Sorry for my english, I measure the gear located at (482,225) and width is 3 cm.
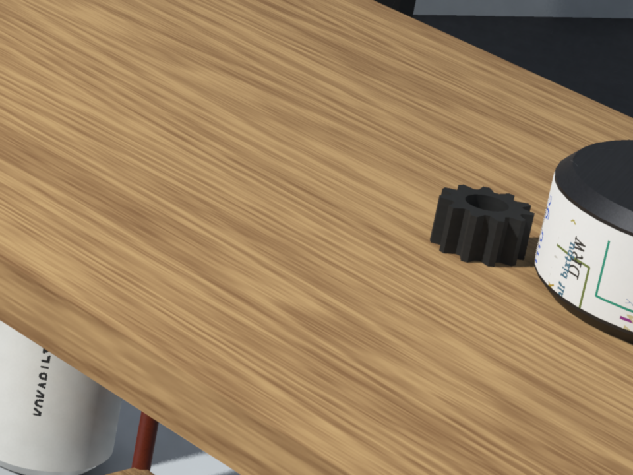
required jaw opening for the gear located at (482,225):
3 cm
